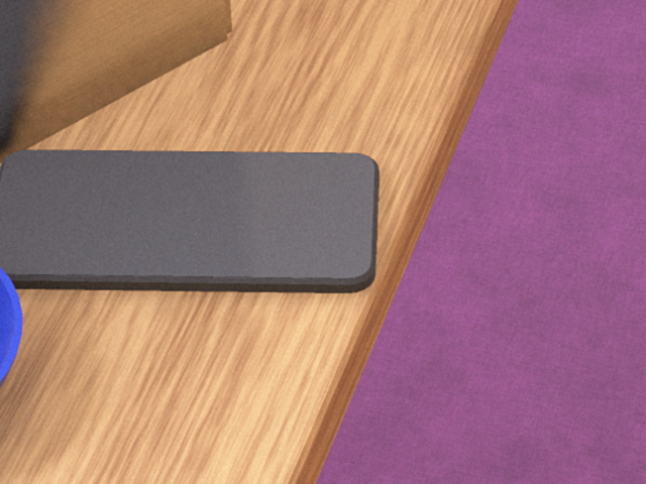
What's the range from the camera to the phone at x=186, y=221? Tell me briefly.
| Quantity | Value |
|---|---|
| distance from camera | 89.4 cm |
The camera sees the phone at x=186, y=221 at a depth of 89.4 cm.
